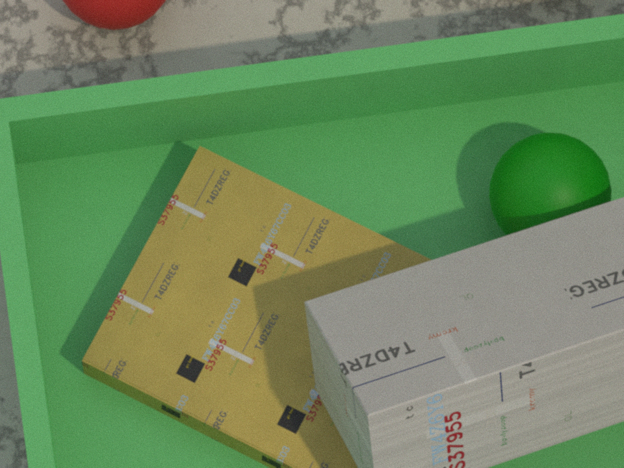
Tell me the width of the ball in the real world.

Approximately 0.06 m.

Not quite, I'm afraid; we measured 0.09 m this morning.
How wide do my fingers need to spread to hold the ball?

0.09 m

